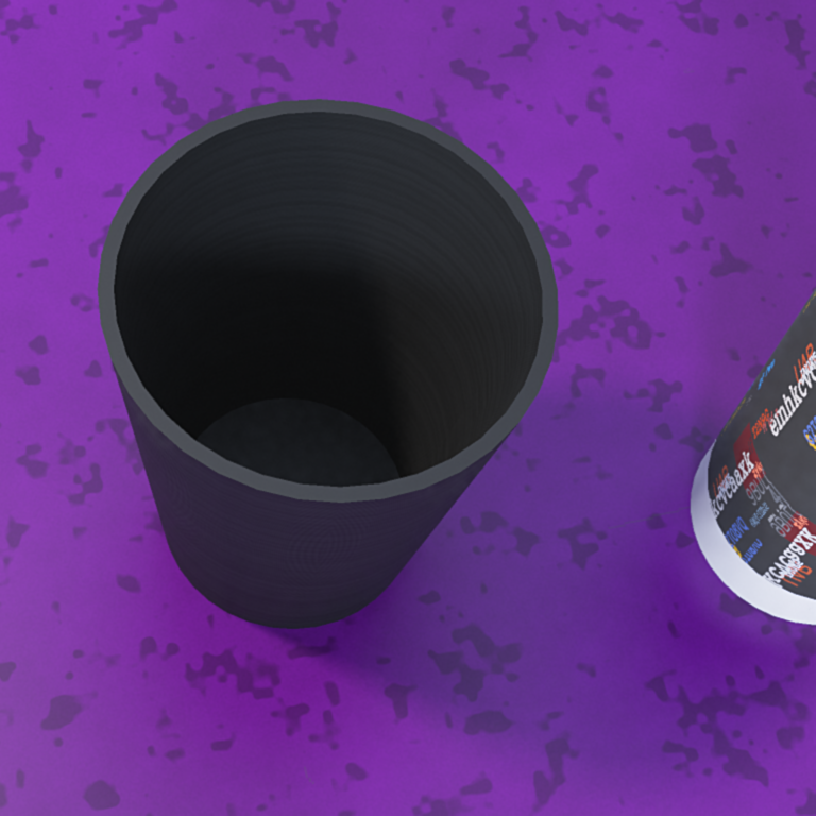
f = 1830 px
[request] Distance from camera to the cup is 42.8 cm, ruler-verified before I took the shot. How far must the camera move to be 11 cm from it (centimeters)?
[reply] 31.8
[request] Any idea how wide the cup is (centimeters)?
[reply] 8.5
